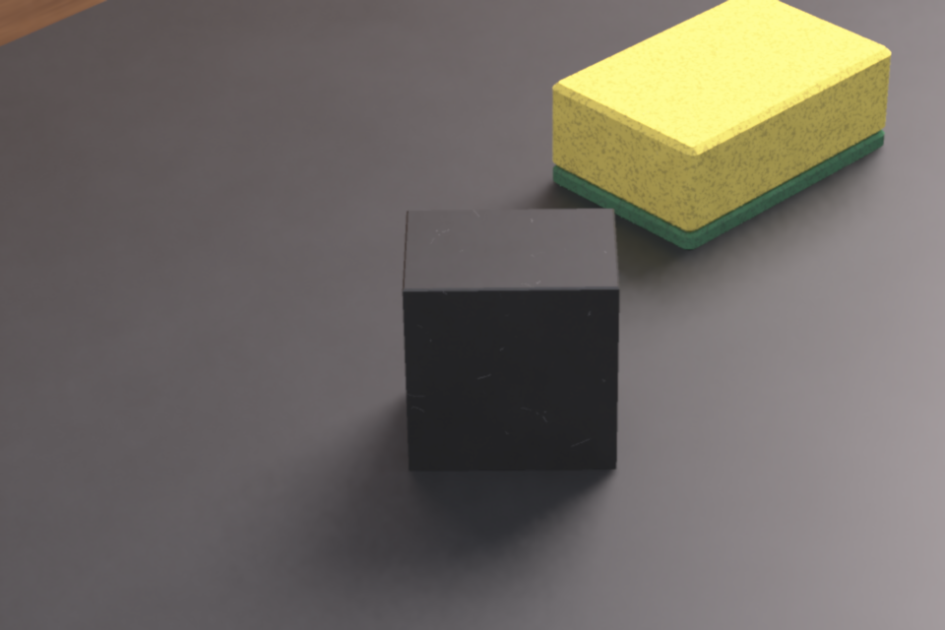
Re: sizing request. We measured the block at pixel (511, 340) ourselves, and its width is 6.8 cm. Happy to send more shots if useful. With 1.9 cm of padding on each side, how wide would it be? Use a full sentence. That would be 10.6 cm.
